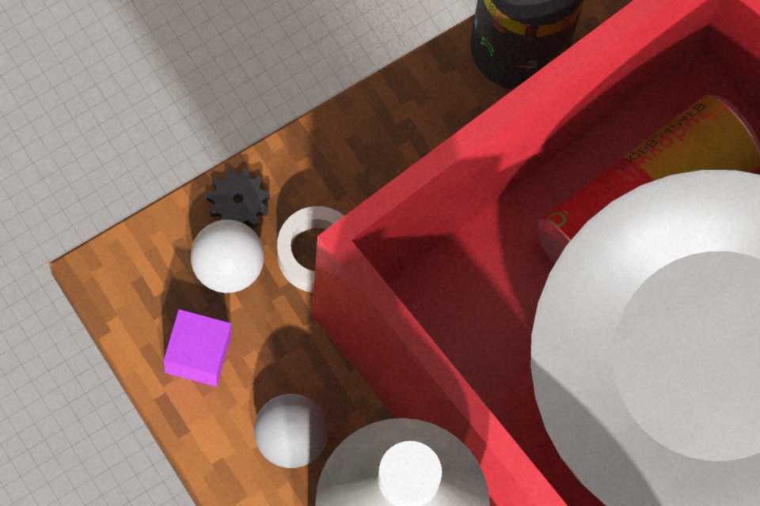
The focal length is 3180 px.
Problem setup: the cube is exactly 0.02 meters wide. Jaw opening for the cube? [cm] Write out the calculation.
Actual size ≈ 2.0 cm (from the question)
No estimate is needed, so the answer is 2.0 cm.
